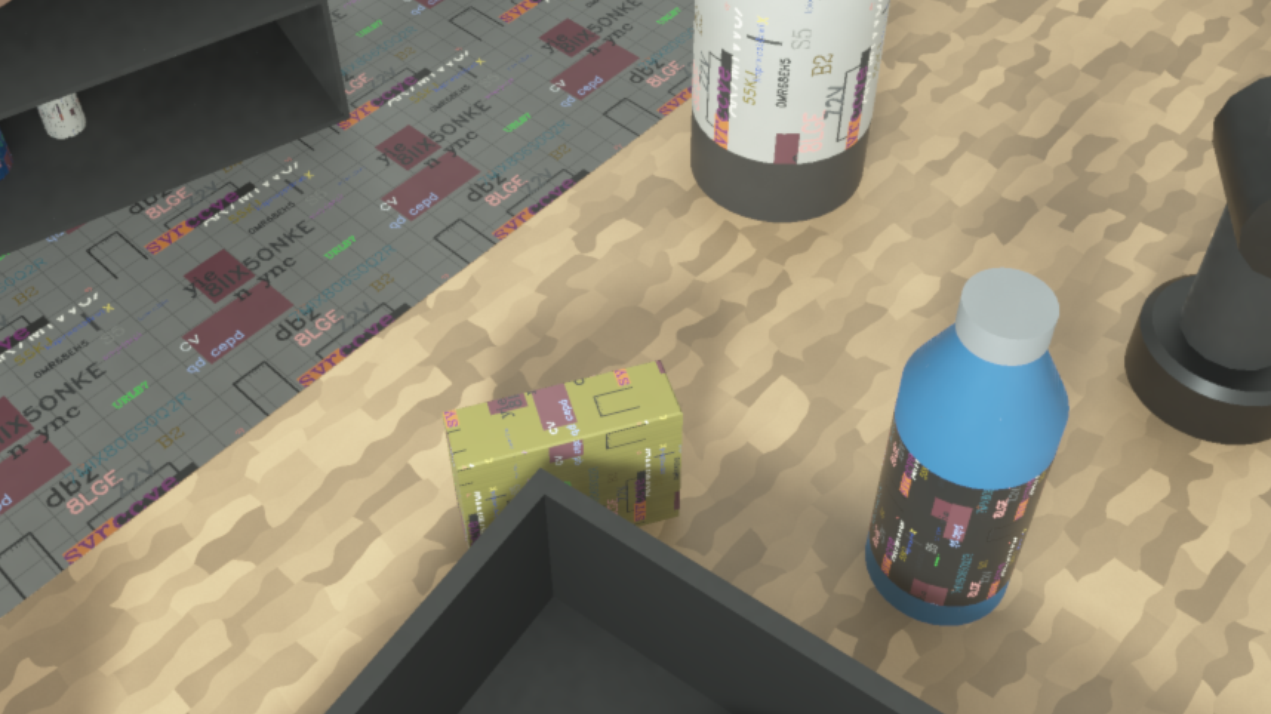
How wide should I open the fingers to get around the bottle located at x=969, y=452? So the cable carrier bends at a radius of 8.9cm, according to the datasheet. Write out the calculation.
Depth ~ 47.8 cm
Edges: (891, 428), (1051, 464)
Span in the image = sqrt((1051 - 891)**2 + (464 - 428)**2) = 164 px
Focal length ~ 1410 px
True span = depth * span in the image / focal length = 47.8 * 164 / 1410 = 5.6 cm
